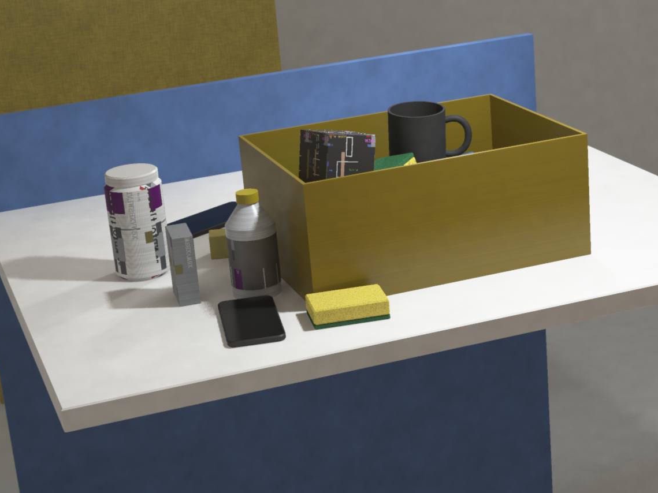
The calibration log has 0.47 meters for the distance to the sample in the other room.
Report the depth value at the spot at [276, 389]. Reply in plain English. The spot at [276, 389] has a depth from the camera of 2.72 meters.
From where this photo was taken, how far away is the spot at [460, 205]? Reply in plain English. The camera is separated from the spot at [460, 205] by 1.92 meters.
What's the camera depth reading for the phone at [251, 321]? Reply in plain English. Along the camera's viewing axis, the phone at [251, 321] is 1.85 meters out.
